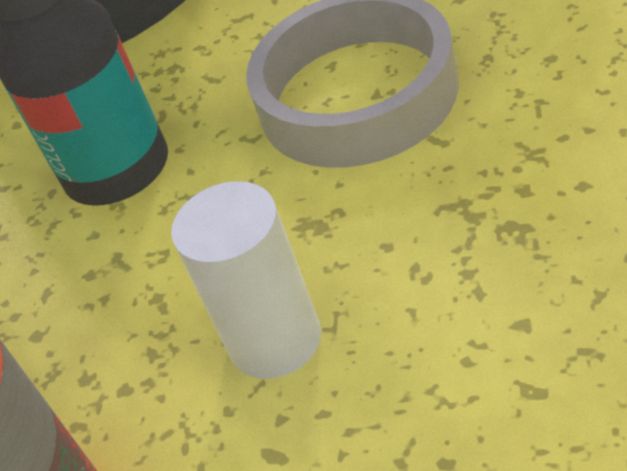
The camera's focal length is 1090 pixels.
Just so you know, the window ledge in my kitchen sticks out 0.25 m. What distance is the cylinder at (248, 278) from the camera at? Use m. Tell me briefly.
0.359 m from the camera.
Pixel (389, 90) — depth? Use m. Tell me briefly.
0.492 m.
